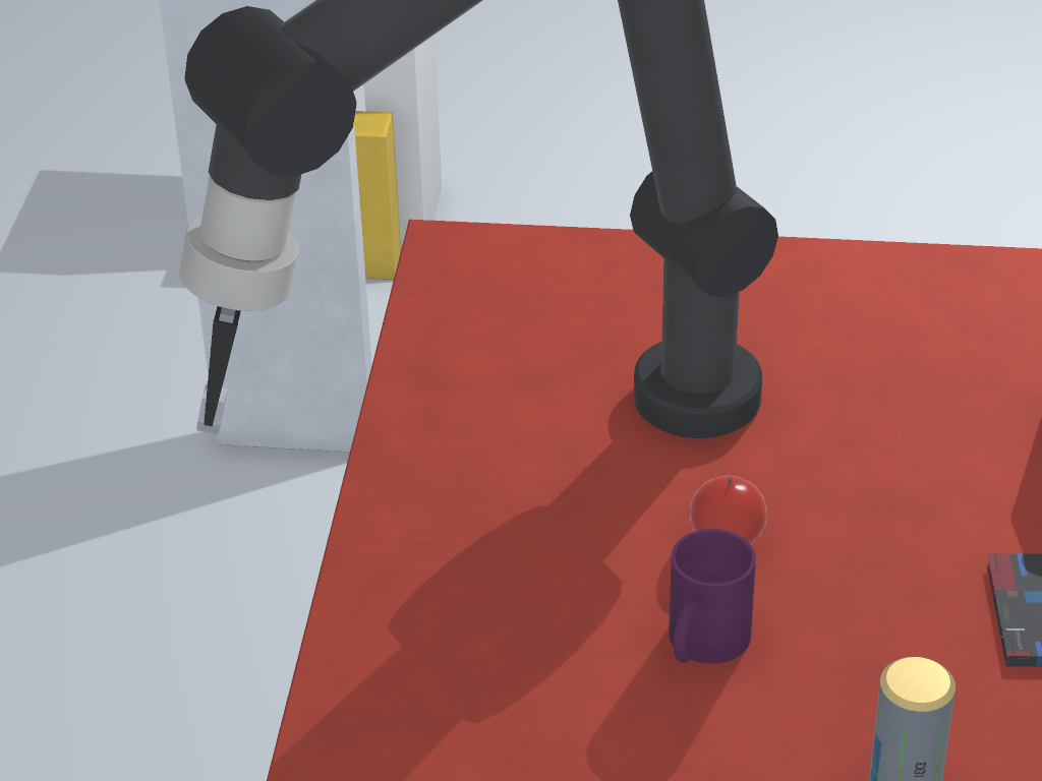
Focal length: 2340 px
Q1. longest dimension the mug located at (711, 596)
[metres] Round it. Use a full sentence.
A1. The span of the mug located at (711, 596) along its longest direction is 0.1 metres.

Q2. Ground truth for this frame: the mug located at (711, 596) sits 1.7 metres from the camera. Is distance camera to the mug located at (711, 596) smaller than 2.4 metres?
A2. yes

